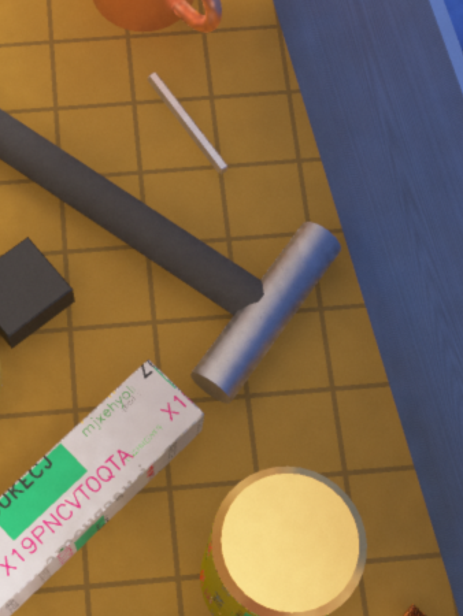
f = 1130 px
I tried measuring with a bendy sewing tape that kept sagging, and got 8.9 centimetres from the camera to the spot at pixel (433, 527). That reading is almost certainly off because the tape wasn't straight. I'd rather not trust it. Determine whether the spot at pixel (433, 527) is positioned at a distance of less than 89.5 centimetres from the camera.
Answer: yes
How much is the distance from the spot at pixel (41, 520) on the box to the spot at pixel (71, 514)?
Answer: 1.5 centimetres
